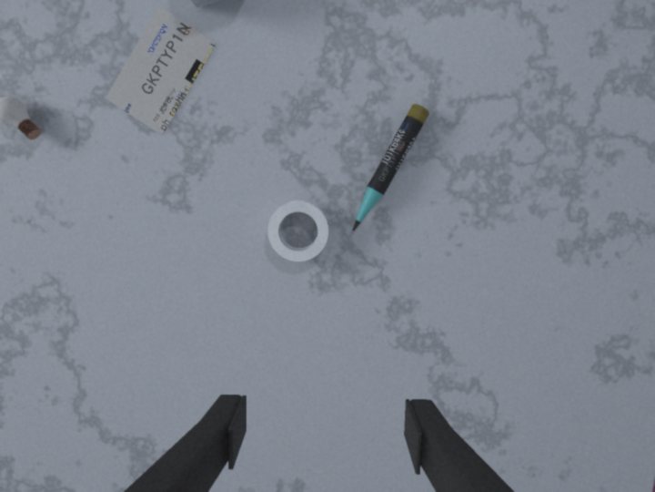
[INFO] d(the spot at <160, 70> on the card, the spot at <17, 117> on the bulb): 11.6 centimeters
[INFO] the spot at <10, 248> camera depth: 39.8 centimeters
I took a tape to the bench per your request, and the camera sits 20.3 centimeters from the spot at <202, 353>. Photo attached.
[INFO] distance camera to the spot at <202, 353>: 20.3 centimeters
